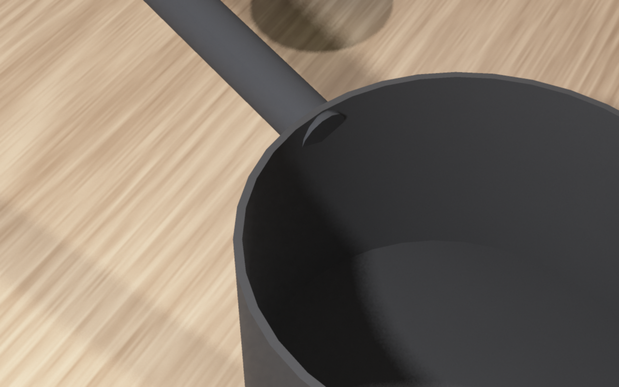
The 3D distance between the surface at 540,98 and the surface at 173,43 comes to 23.4 centimeters.
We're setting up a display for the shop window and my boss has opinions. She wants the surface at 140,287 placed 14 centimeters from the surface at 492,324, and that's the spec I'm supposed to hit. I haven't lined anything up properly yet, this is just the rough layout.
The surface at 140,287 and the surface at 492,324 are 14.9 centimeters apart.
